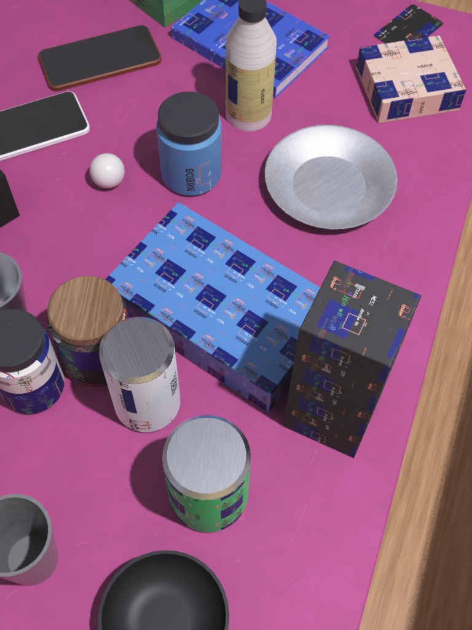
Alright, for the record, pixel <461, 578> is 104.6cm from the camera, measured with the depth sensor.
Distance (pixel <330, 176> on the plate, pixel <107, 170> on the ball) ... 19.8cm
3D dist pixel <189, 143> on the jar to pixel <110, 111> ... 14.6cm
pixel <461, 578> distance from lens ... 104.6cm
